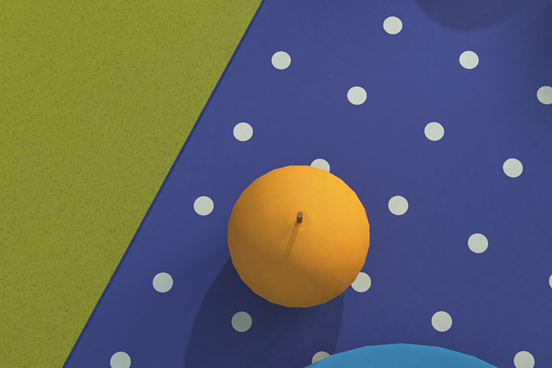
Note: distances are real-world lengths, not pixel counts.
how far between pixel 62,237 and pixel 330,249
98.8cm
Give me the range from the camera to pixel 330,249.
49.5cm
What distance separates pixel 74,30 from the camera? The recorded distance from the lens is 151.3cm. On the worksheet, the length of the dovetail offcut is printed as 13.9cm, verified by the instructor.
151.3cm
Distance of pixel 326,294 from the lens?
50.6cm
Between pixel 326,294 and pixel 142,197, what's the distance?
96.5cm
